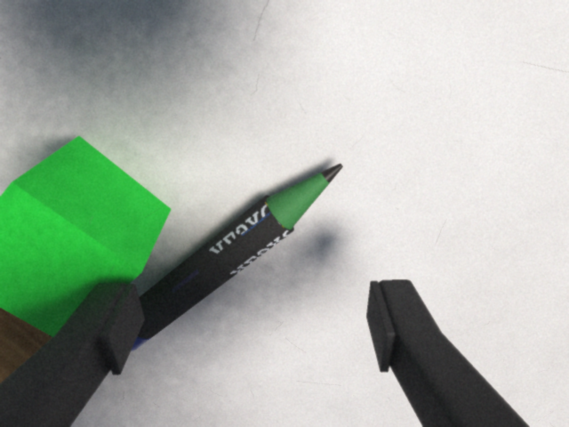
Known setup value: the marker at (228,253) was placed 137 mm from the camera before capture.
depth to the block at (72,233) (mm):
104
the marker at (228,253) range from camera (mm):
137
